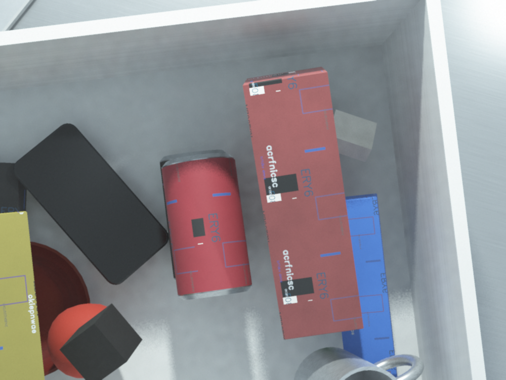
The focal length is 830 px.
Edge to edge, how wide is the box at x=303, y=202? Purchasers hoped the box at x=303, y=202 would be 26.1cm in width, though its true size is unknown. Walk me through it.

Depth ~ 66.7 cm
Edge pixels: (262, 209), (344, 197)
Apparent size = sqrt((344 - 262)**2 + (209 - 197)**2) = 83 px
Real size = depth * apparent size / focal length = 66.7 * 83 / 830 = 6.7 cm
